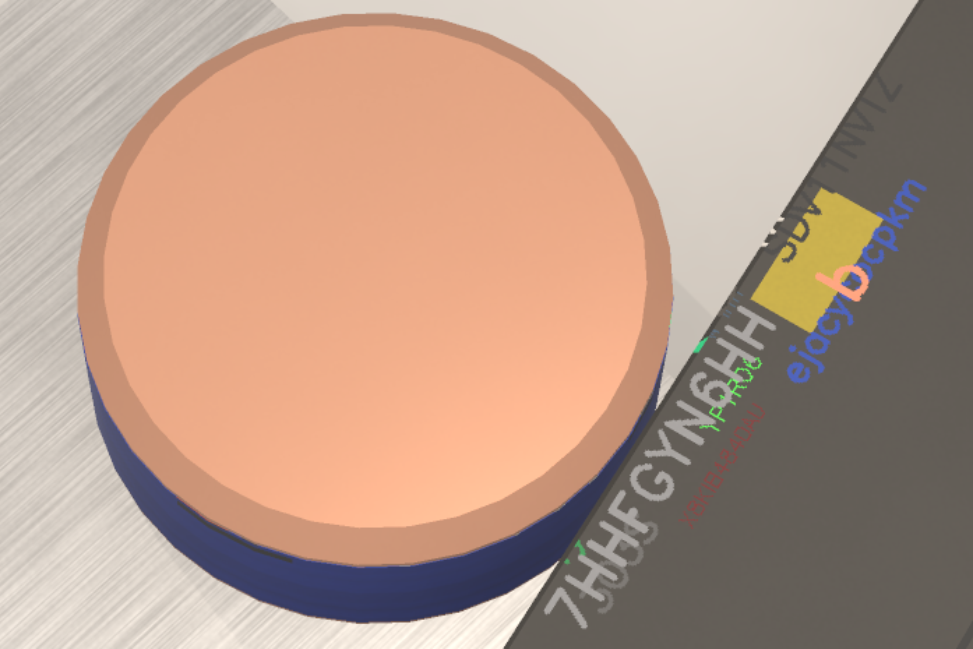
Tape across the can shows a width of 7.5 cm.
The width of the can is 7.5 cm.
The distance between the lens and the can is 50.7 cm.
